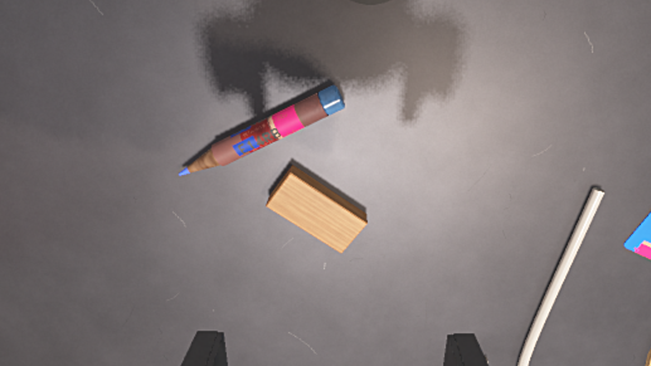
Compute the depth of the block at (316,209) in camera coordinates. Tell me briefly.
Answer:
Roughly 27.3 cm.
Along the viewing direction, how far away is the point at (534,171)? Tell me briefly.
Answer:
Looks like 27.3 cm.
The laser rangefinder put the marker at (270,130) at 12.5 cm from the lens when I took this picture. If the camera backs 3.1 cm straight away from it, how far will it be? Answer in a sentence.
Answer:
It works out to 15.6 cm.
